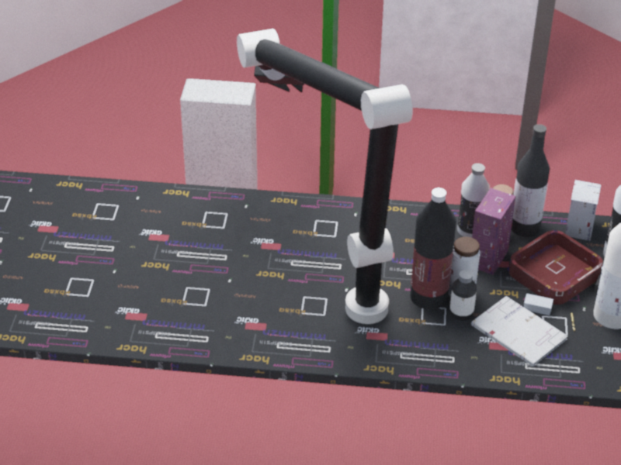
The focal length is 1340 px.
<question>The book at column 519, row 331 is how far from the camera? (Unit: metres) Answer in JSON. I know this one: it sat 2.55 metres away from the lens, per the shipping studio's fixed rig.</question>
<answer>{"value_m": 2.55}</answer>
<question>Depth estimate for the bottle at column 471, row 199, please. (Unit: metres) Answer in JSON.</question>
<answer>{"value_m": 2.7}</answer>
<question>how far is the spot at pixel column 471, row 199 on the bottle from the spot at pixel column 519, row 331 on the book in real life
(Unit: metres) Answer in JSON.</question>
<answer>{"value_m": 0.3}</answer>
